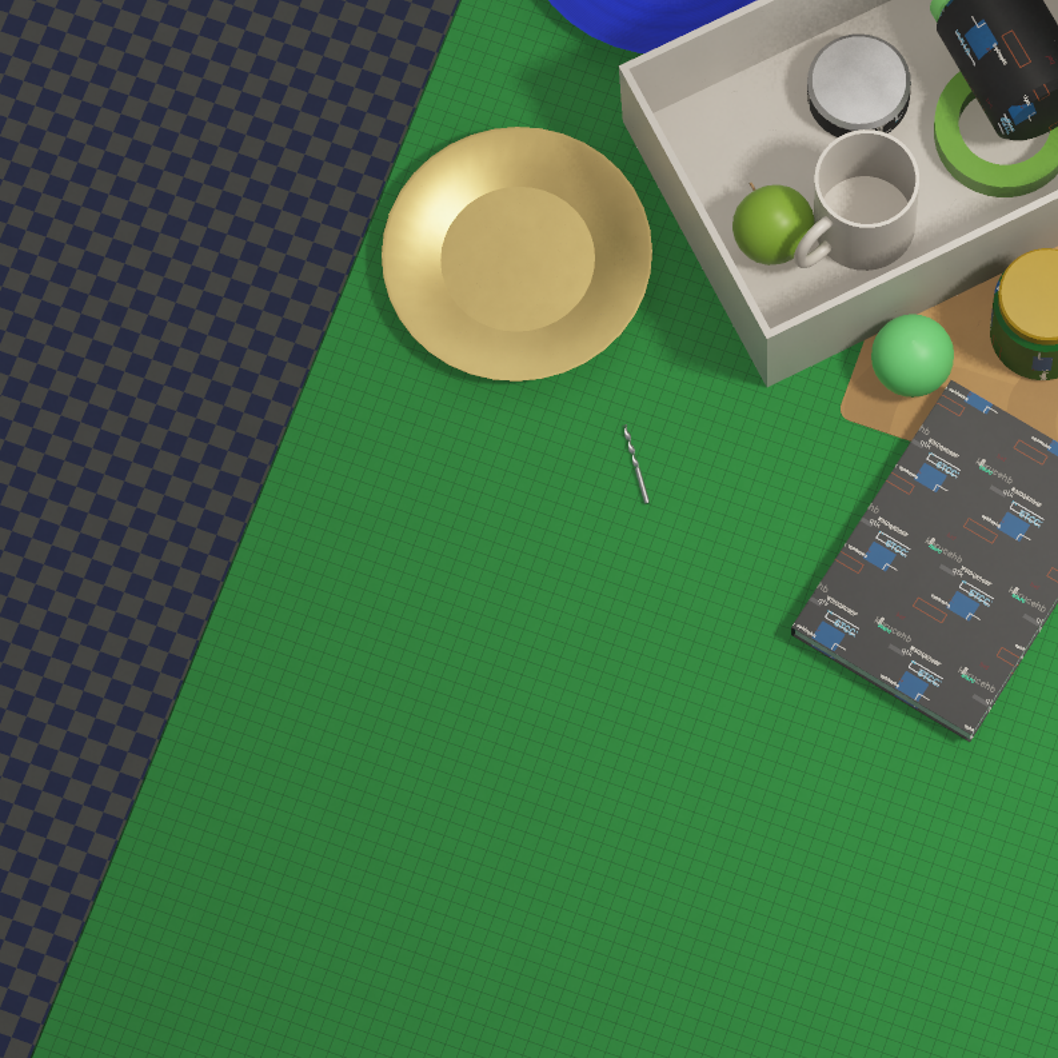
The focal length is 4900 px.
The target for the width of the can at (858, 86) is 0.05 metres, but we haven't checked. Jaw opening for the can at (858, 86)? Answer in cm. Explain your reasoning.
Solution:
Distance ≈ 401.1 cm
Endpoints: (808, 88), (910, 80)
Size in the image = √((910 - 808)² + (88 - 80)²) = 102 px
Actual size = distance · size in the image / focal length = 401.1 · 102 / 4900 = 8.3 cm
